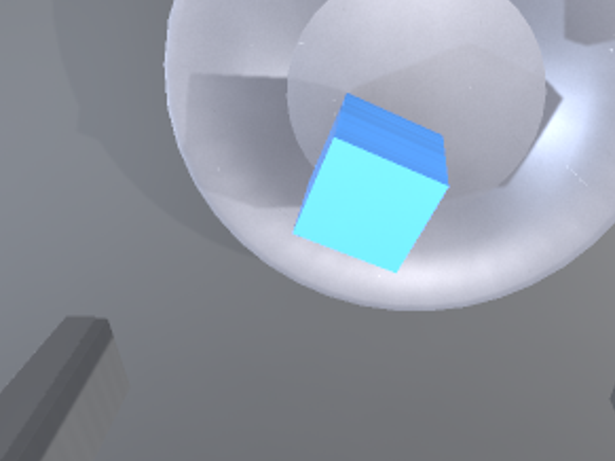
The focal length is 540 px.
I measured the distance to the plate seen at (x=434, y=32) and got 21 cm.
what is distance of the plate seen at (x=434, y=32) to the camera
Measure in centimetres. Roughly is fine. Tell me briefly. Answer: The depth is 21 cm.
